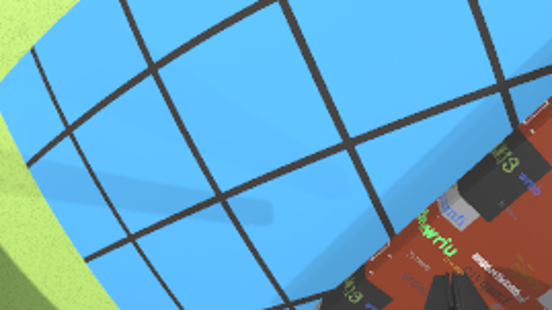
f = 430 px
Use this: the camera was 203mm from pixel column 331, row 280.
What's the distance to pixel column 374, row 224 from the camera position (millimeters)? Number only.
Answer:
186
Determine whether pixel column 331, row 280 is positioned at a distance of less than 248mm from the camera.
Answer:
yes
